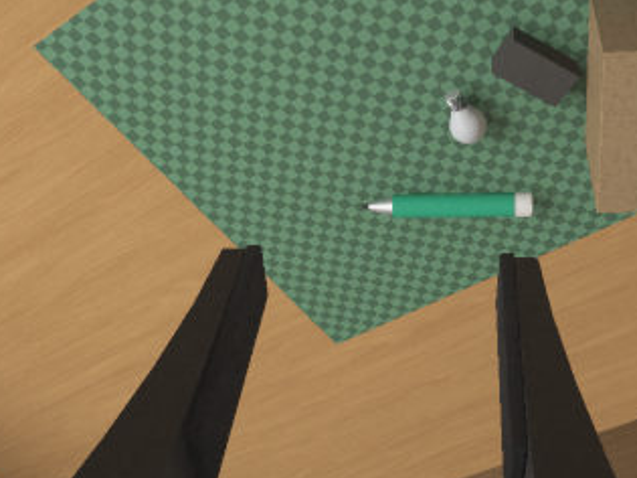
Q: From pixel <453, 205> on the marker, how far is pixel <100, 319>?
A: That's roughly 35.7 cm.
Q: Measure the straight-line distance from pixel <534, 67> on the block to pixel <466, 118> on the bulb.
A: Estimated: 6 cm.
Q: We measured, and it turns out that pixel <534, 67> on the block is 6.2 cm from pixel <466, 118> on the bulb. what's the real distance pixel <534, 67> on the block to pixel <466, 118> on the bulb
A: 6.2 cm
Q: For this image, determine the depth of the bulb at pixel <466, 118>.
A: The depth is 56.8 cm.
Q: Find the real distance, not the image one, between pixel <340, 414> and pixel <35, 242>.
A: It comes to 33.3 cm.
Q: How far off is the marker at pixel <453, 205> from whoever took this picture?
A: 62.6 cm from the camera.
